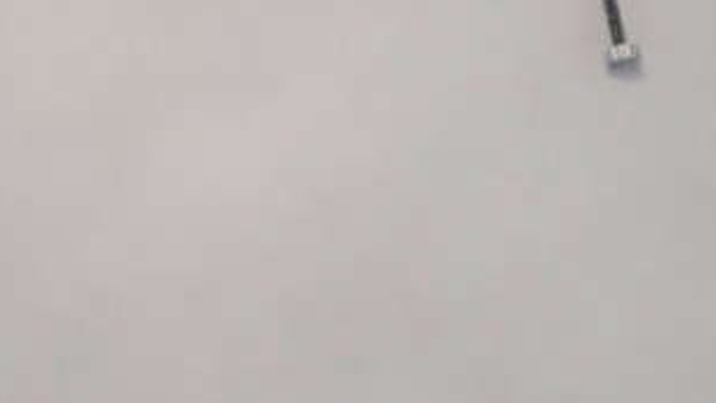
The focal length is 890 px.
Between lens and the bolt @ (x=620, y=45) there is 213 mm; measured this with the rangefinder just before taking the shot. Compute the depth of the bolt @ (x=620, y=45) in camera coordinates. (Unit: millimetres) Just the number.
213
